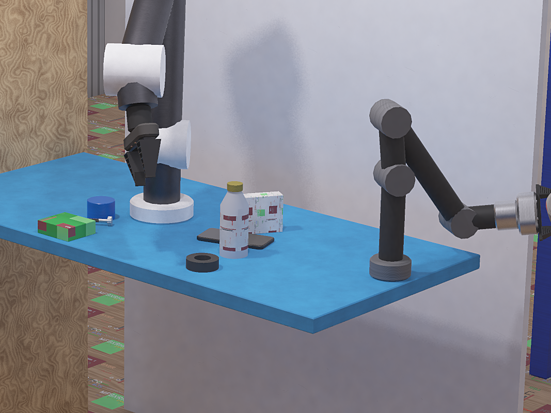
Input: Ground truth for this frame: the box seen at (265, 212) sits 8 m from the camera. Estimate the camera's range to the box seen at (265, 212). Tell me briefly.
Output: According to the information above, 8 m.
